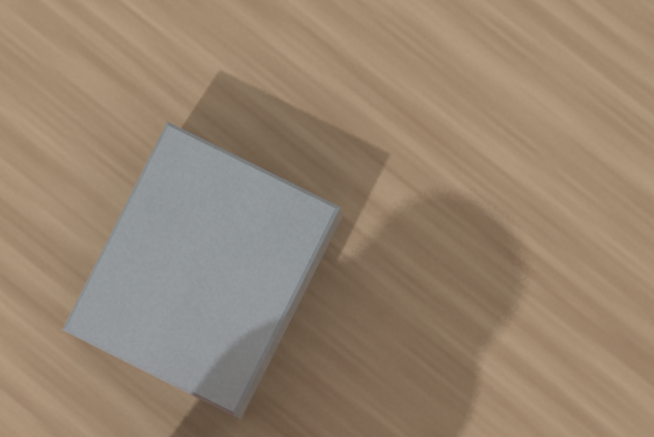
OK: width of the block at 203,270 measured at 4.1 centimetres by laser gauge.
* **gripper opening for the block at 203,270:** 4.1 centimetres
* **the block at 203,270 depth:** 54.3 centimetres
